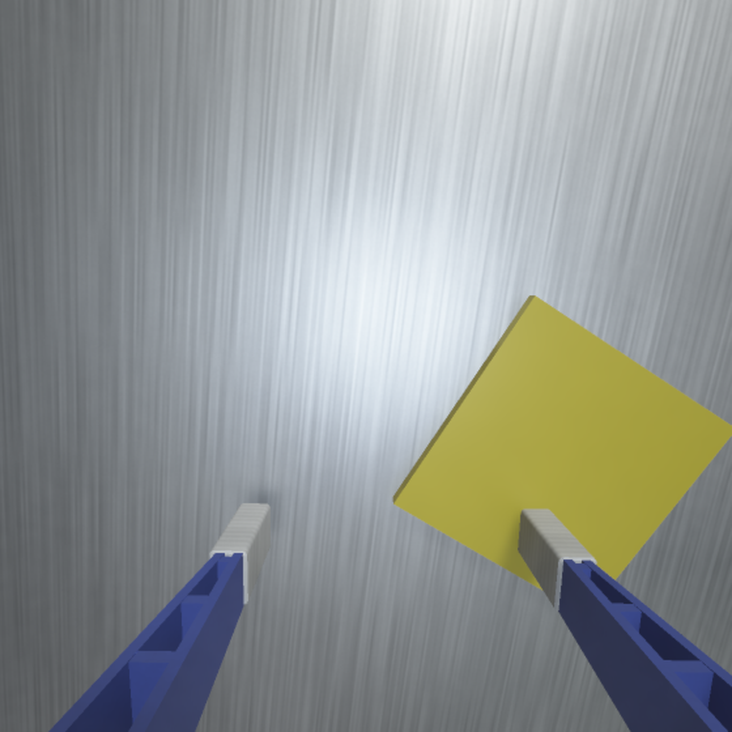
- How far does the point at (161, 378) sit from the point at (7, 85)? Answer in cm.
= 8.2
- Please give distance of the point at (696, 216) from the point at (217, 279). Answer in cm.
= 13
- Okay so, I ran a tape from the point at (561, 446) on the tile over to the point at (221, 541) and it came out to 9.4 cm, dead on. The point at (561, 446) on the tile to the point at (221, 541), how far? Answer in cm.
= 9.4
